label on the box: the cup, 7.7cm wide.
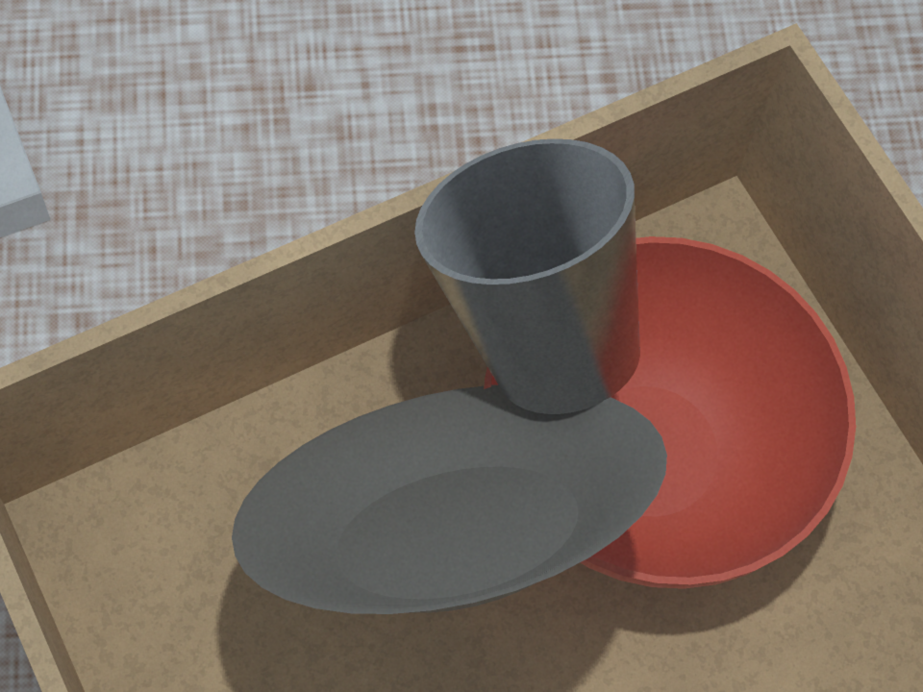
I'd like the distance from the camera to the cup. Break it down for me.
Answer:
Physical size = 7.7 cm (your figure)
Edges: (437, 280), (636, 273)
Size in pixels = √((636 − 437)² + (280 − 273)²) = 199 px
Focal length ≈ 1770 px
Distance from the camera = focal length × physical size ÷ size in pixels = 1770 × 7.7 ÷ 199 = 68.5 cm
